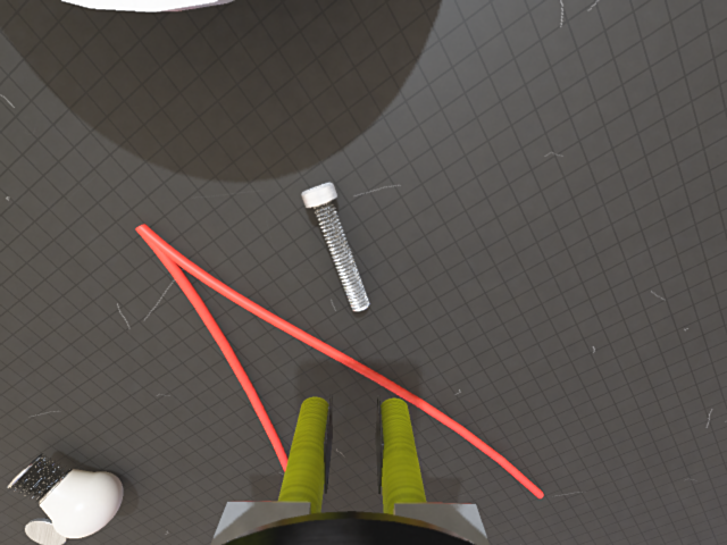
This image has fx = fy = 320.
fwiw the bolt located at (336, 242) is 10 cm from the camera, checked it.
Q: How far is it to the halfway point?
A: 5 cm
